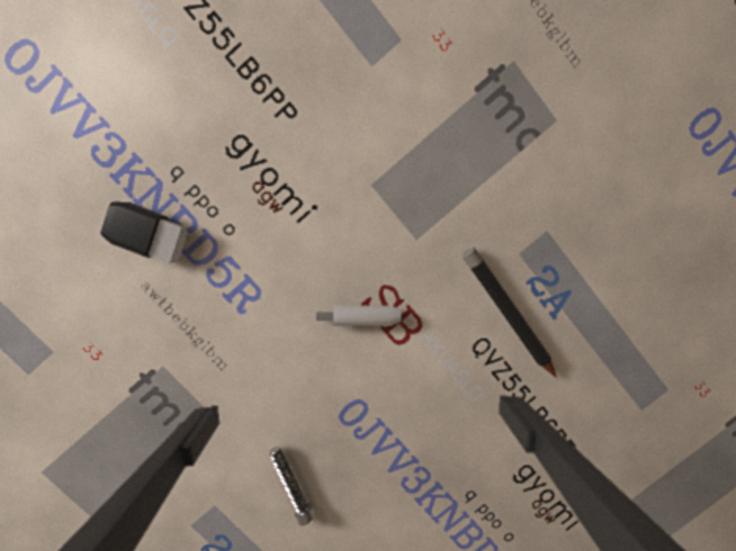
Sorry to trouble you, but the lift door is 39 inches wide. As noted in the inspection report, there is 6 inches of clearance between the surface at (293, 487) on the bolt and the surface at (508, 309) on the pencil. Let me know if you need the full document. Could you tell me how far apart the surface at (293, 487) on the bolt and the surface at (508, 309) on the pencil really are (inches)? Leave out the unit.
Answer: 6
